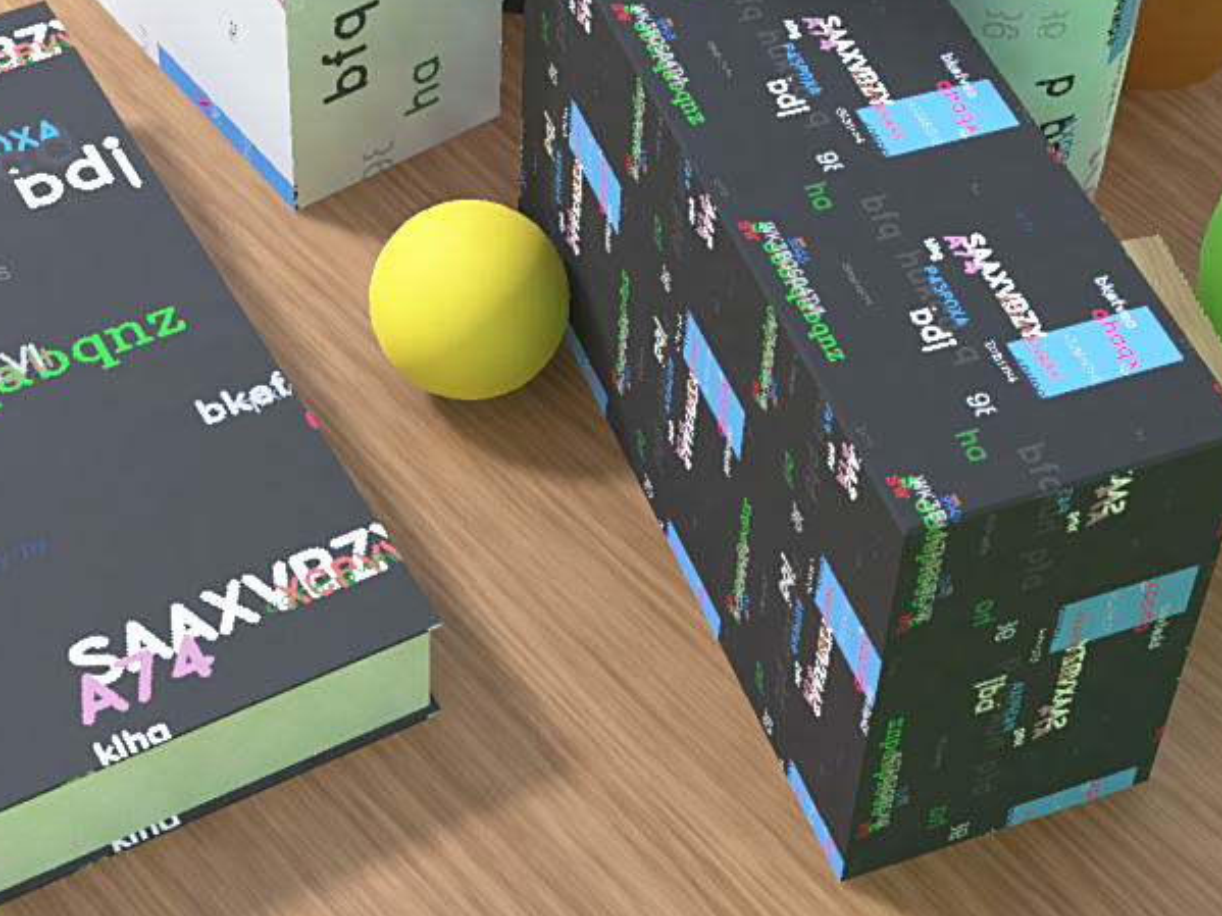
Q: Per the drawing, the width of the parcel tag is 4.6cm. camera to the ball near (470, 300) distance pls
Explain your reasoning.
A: Actual size ≈ 3.9 cm
Edge pixels: (370, 299), (568, 299)
Size in the image = 568 - 370 = 198 px
Focal length ≈ 2850 px
Depth = focal length * actual size / size in the image = 2850 * 3.9 / 198 = 56.1 cm
